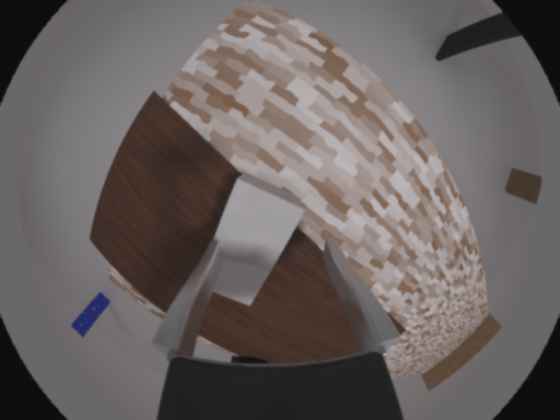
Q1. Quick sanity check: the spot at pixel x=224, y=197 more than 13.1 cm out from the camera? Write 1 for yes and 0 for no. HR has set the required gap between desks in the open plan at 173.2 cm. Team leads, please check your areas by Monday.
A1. 1

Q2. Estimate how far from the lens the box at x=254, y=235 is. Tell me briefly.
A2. Roughly 16.2 cm from the viewpoint.

